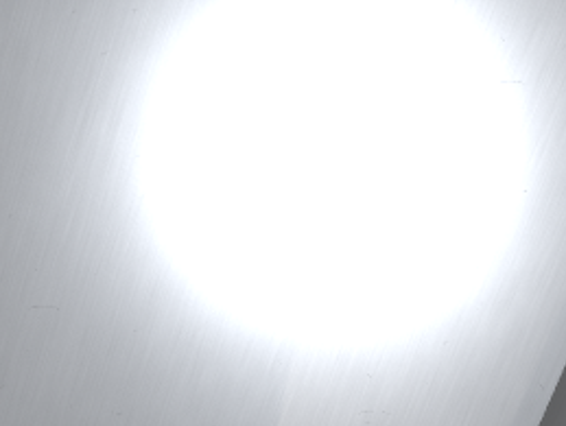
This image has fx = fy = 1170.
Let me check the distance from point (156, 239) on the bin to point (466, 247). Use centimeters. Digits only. 8.4
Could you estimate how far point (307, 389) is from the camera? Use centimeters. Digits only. 32.7
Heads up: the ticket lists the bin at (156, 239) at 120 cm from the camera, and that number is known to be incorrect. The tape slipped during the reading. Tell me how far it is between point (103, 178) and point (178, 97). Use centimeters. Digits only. 2.9
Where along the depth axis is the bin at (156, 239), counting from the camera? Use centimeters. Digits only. 31.5
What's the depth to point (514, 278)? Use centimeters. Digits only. 32.6
